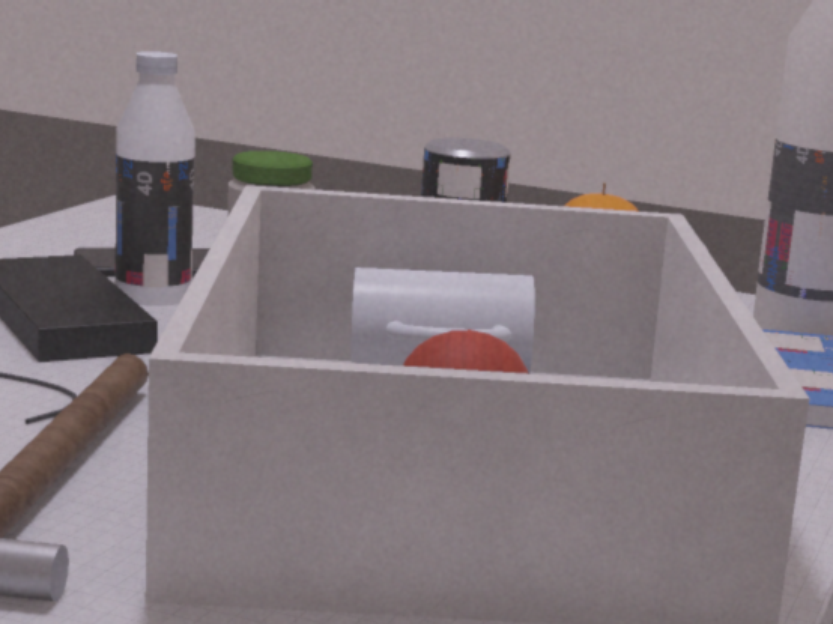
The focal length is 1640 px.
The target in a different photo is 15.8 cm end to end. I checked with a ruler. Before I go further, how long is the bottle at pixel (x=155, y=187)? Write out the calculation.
Depth ≈ 122.8 cm
Opposite edges: (155, 53), (155, 305)
Apparent size = 305 − 53 = 252 px
Real size = depth × apparent size ÷ focal length = 122.8 × 252 ÷ 1640 = 18.9 cm
